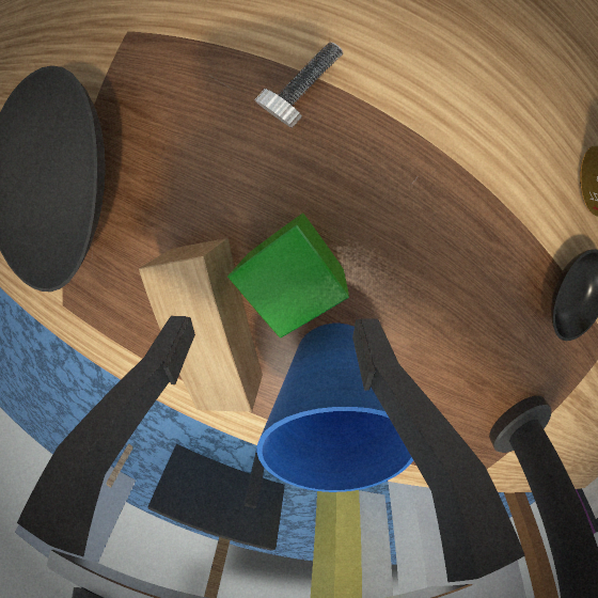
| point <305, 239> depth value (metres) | 0.136 |
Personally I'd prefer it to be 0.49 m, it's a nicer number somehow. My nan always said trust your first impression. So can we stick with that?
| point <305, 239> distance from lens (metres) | 0.136 |
